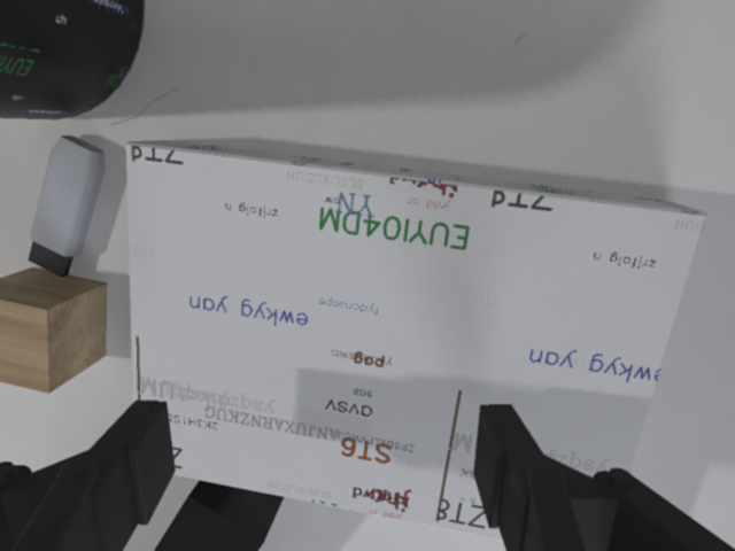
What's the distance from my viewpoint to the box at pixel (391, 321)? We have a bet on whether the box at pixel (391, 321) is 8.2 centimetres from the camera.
About 14.9 centimetres
